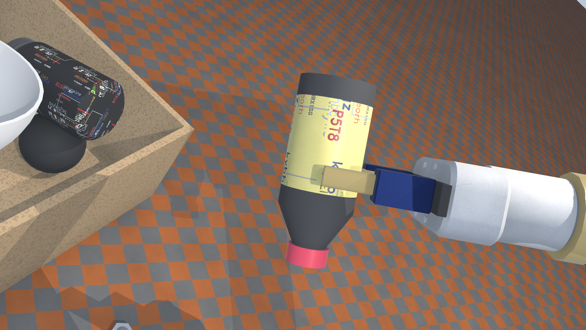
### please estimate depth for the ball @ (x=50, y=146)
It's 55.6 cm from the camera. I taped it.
55.6 cm

